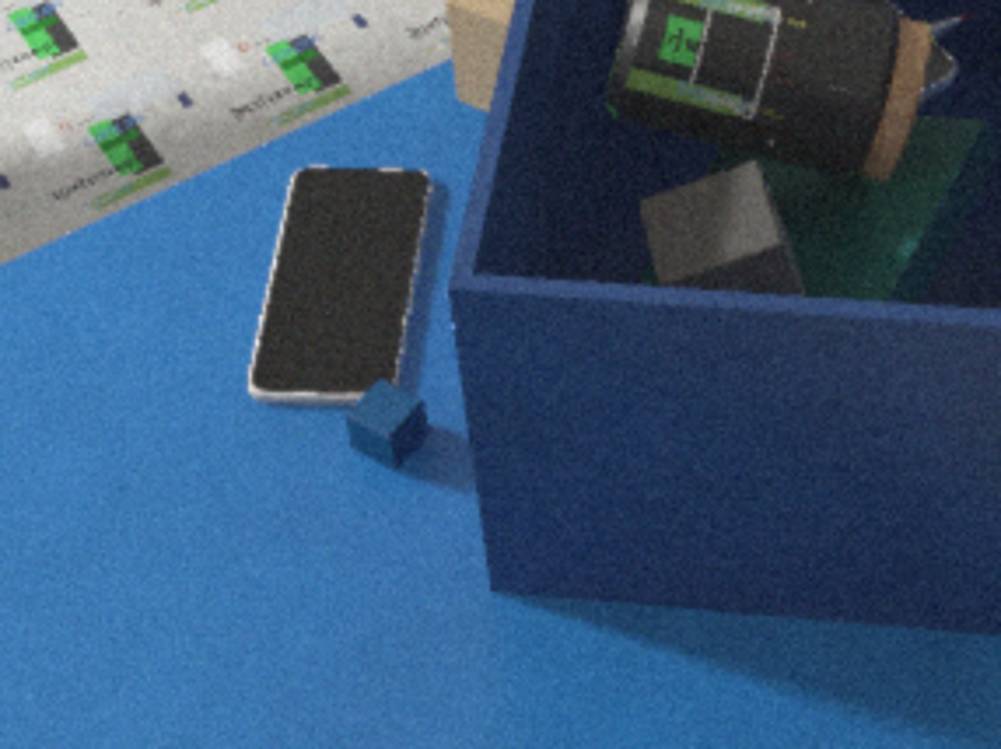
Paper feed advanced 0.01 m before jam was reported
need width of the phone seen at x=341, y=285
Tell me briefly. In reality, the phone seen at x=341, y=285 is 0.08 m wide.
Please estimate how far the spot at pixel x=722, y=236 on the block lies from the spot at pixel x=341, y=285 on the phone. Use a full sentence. A straight line from the spot at pixel x=722, y=236 on the block to the spot at pixel x=341, y=285 on the phone would be 0.28 m long.
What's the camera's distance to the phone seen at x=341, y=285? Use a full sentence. The camera sees the phone seen at x=341, y=285 at a depth of 1.6 m.
